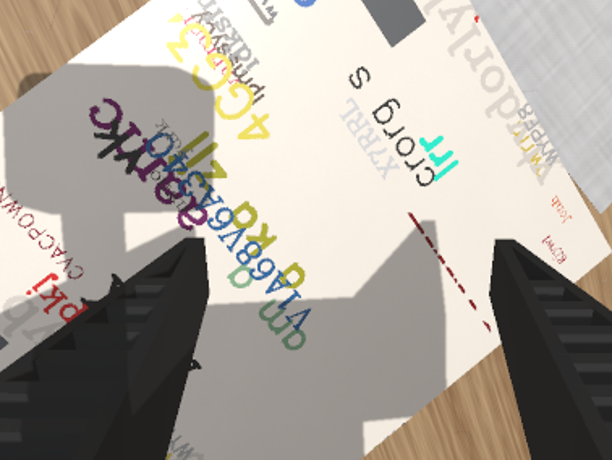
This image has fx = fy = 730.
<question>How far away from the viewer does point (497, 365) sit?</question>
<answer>The depth is 268 mm.</answer>
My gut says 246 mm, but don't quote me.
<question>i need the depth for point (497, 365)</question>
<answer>Estimated at 268 mm.</answer>
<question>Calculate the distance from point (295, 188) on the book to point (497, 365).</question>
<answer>Approximately 117 mm.</answer>
